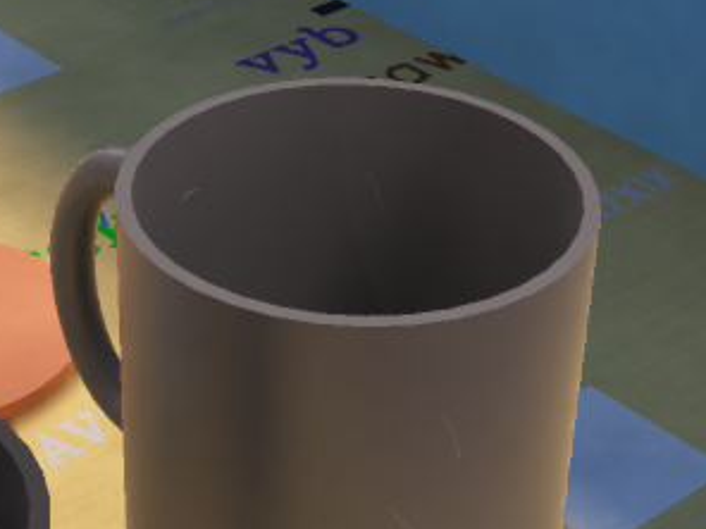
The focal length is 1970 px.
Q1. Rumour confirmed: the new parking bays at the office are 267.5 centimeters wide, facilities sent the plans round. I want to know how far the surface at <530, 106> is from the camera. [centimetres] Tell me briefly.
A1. Approximately 61.9 centimeters.

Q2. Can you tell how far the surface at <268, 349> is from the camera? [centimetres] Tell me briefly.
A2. I'd estimate 33.1 centimeters.

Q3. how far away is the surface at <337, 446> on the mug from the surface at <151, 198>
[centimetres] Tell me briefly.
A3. Approximately 7 centimeters.

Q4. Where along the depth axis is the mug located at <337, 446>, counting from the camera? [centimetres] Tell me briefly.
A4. The depth is 33.9 centimeters.

